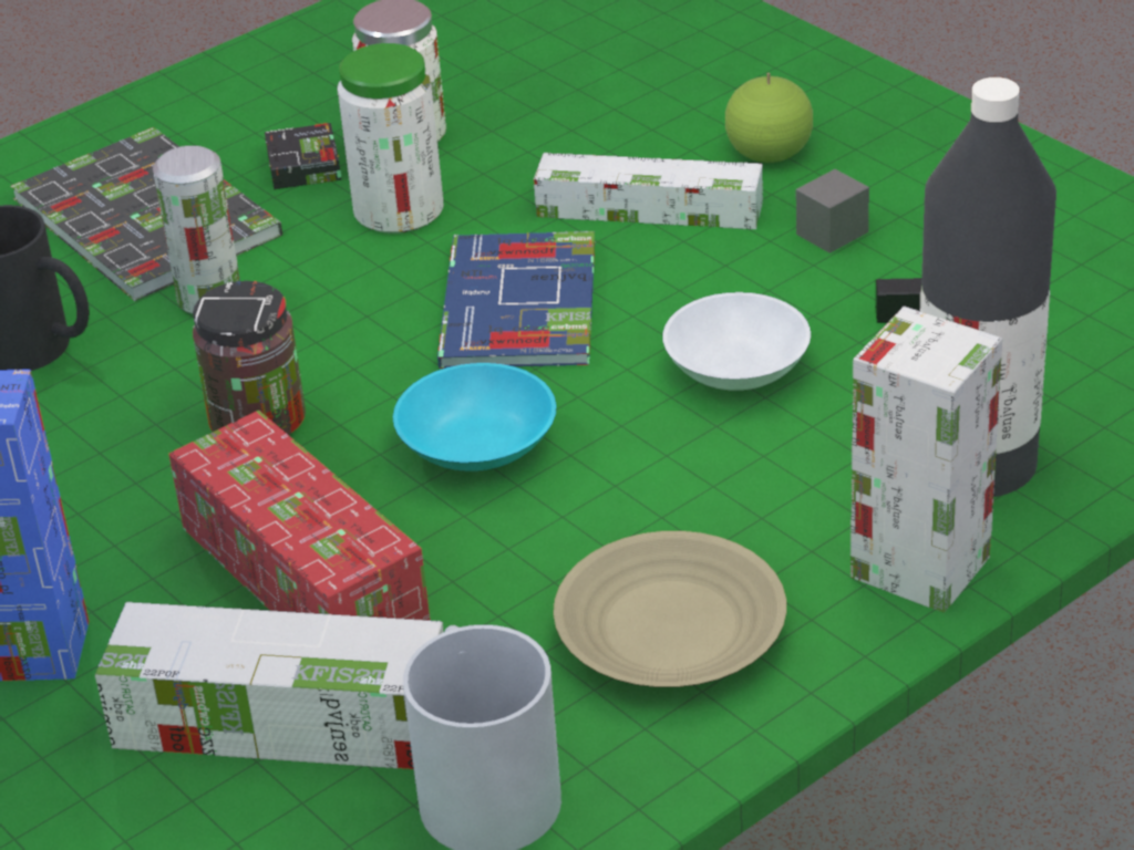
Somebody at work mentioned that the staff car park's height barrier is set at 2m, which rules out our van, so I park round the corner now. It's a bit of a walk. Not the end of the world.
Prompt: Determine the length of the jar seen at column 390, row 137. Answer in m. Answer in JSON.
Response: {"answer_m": 0.16}

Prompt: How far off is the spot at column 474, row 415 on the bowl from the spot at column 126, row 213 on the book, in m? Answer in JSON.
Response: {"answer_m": 0.43}

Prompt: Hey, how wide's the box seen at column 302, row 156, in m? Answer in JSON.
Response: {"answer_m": 0.06}

